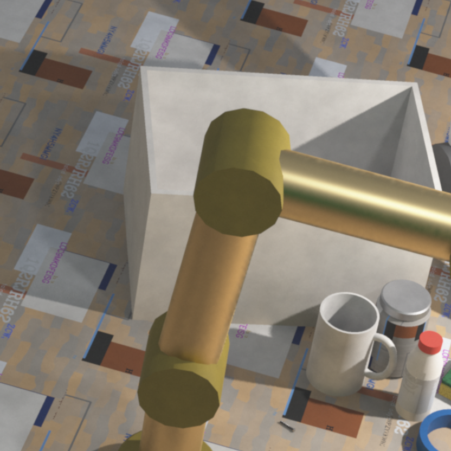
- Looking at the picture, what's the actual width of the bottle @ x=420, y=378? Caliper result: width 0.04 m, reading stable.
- 0.04 m
